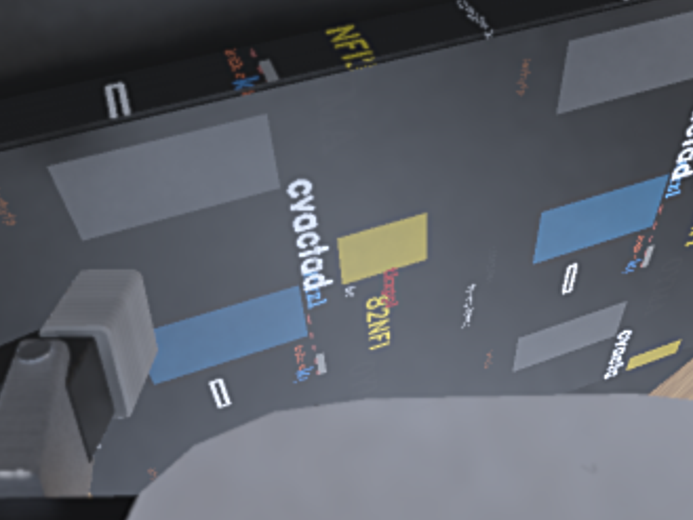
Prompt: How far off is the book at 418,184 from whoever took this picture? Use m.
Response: It's about 0.17 m away.

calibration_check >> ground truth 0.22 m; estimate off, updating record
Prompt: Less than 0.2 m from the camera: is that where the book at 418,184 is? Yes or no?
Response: no

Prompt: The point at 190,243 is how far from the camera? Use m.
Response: 0.207 m from the camera.

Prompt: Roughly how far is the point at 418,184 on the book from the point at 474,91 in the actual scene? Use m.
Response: It comes to 0.034 m.

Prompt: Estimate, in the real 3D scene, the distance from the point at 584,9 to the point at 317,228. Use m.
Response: 0.099 m

